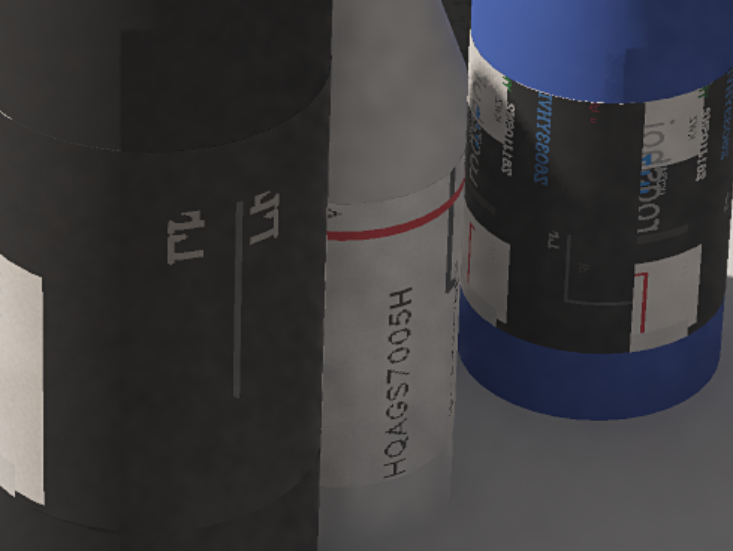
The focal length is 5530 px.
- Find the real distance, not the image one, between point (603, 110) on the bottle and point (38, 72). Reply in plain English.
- The distance from point (603, 110) on the bottle to point (38, 72) is 14.3 cm.
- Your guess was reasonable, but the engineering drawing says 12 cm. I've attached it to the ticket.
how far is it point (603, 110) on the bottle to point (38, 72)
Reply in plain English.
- The distance from point (603, 110) on the bottle to point (38, 72) is 12 cm.
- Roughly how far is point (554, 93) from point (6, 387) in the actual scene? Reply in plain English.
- Taking depth into account, point (554, 93) and point (6, 387) are 10.6 cm apart.
